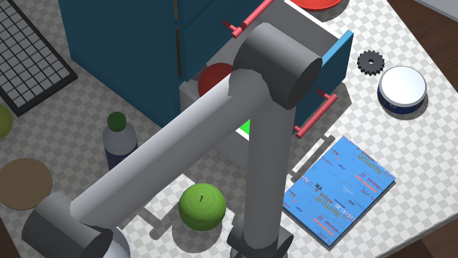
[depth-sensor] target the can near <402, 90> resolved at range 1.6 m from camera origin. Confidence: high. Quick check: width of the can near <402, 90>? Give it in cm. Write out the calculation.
Distance = 160.0 cm (from the question)
Edges: (378, 84), (425, 95)
Span in pixels = sqrt((425 - 378)^2 + (95 - 84)^2) = 48 px
Focal length: about 1100 px
True span = distance * span in pixels / focal length = 160.0 * 48 / 1100 = 7.0 cm
